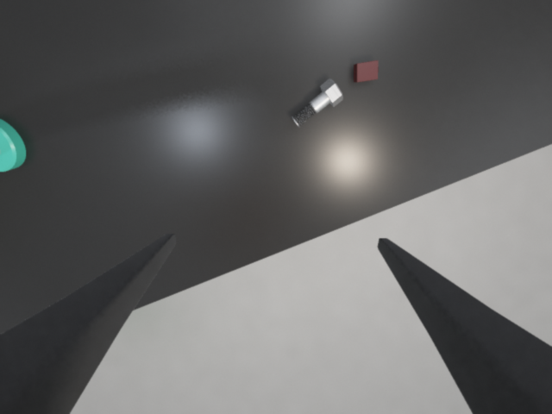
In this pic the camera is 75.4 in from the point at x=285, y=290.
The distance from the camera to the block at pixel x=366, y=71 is 15 in.
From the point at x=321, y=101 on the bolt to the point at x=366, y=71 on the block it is 3.1 in.
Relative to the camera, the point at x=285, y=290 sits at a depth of 75.4 in.
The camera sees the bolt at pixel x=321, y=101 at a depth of 15.5 in.
